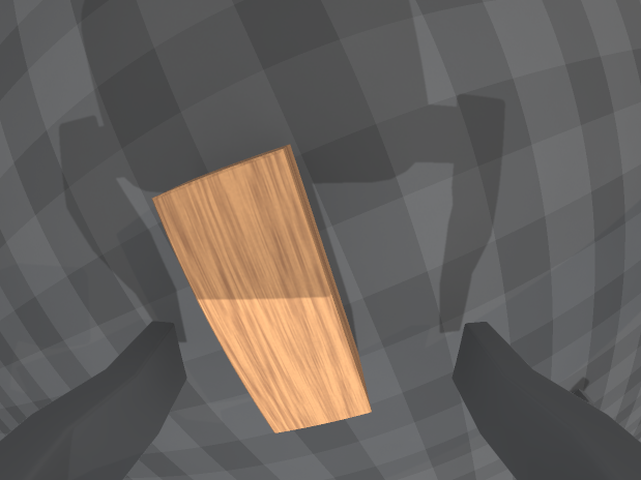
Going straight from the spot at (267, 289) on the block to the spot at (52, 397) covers 0.165 m.
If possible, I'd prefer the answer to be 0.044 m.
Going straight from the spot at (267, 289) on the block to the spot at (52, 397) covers 0.165 m.
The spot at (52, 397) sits 0.125 m from the camera.
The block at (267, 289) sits 0.073 m from the camera.
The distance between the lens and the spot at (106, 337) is 0.112 m.
